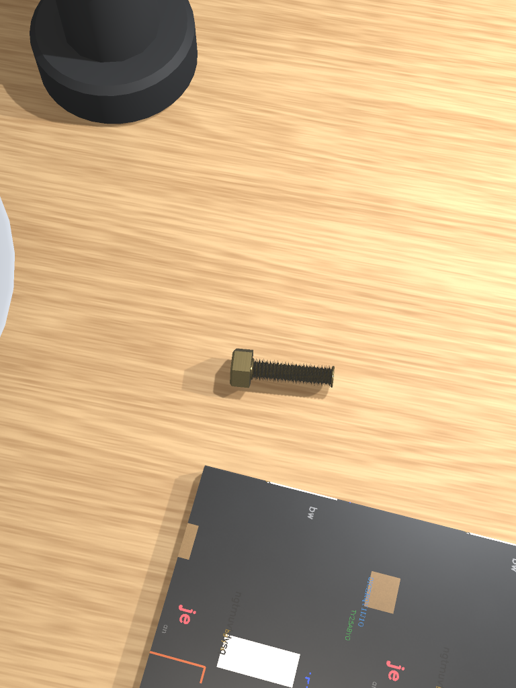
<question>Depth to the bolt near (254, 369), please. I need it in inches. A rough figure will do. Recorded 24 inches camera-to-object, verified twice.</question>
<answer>24 inches</answer>
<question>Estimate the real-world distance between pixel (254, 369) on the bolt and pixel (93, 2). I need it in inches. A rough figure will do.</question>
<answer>9 inches</answer>
